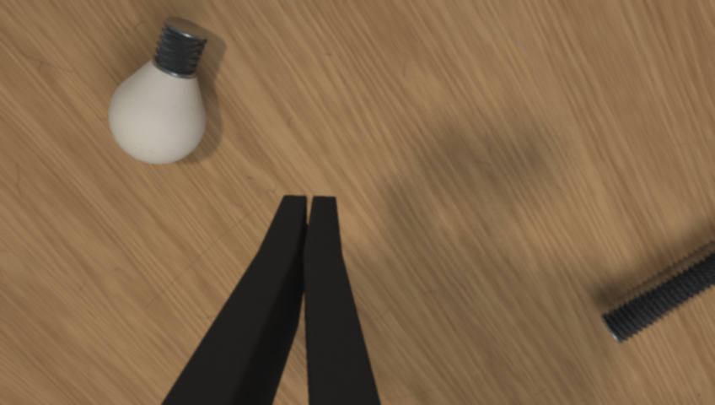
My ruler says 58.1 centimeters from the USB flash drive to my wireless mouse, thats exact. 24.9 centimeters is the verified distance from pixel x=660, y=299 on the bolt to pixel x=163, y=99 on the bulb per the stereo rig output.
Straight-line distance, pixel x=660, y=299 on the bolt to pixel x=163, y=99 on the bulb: 24.9 centimeters.
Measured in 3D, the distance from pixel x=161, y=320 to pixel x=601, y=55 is 26.5 centimeters.
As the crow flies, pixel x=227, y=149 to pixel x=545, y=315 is 18.9 centimeters.
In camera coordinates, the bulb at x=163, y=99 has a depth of 26.2 centimeters.
